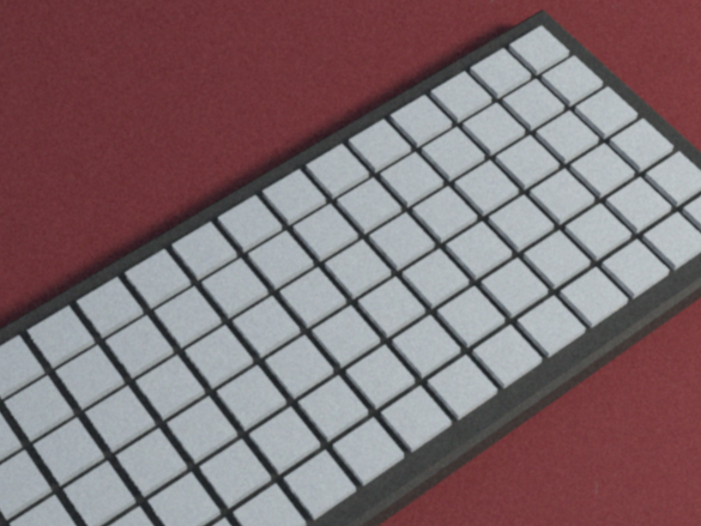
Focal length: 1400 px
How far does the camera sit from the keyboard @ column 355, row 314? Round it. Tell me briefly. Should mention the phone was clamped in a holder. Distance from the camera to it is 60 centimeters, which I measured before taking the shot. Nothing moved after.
In camera coordinates, the keyboard @ column 355, row 314 has a depth of 60 centimeters.

